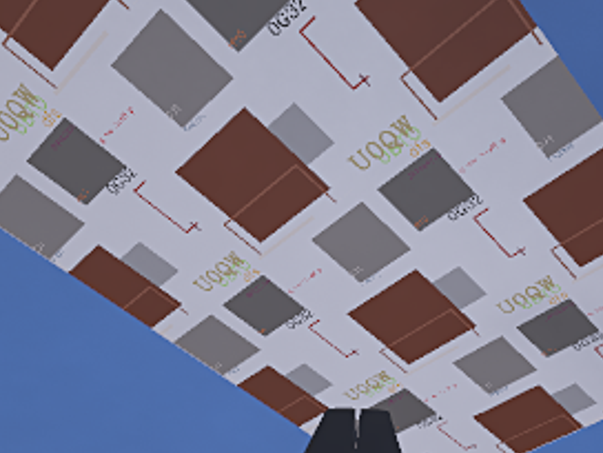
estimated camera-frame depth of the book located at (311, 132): 12.8cm
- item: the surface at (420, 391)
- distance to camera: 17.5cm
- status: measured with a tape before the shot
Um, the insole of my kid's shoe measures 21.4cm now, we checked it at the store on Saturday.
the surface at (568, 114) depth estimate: 11.2cm
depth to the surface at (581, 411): 16.7cm
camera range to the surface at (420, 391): 17.5cm
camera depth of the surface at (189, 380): 24.5cm
